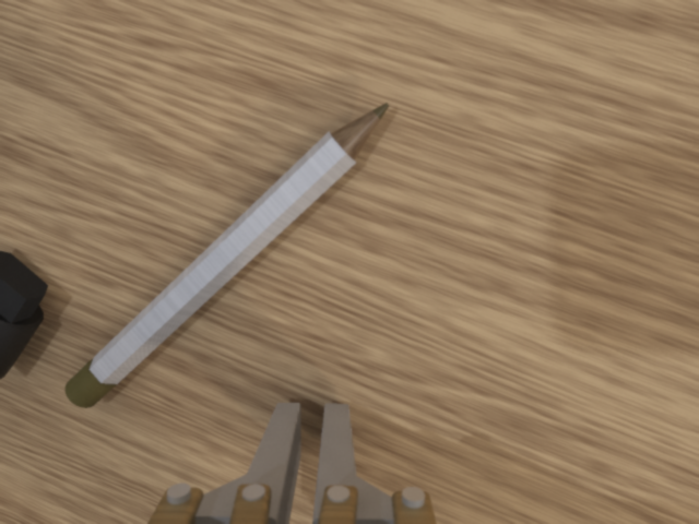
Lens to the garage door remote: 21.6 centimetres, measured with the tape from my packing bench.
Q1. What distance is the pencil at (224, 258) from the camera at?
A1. 13.5 centimetres.

